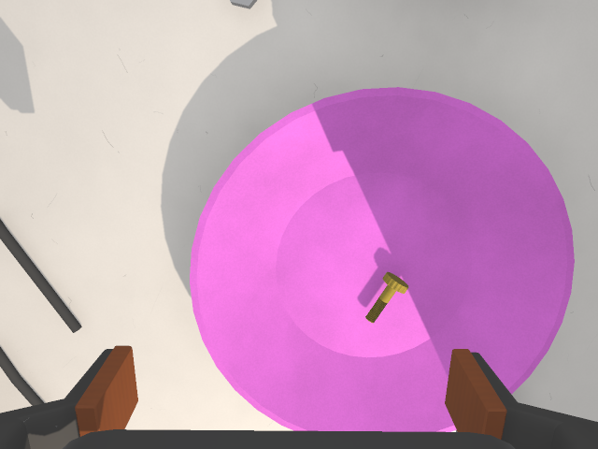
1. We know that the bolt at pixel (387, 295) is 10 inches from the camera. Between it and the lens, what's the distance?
The answer is 10 inches.
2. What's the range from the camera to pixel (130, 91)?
9.4 inches.
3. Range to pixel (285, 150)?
The depth is 8.9 inches.
